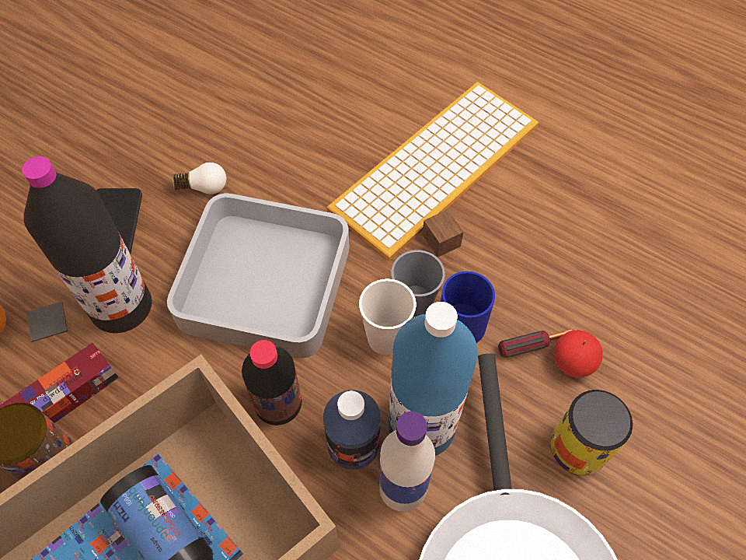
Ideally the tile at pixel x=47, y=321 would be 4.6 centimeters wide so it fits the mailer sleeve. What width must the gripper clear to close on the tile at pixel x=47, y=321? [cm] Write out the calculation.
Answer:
Distance from the camera ≈ 105.3 cm
Edge pixels: (28, 327), (64, 316)
Span in pixels = sqrt((64 - 28)^2 + (327 - 316)^2) = 38 px
Focal length ≈ 750 px
Physical span = distance from the camera * span in pixels / focal length = 105.3 * 38 / 750 = 5.3 cm
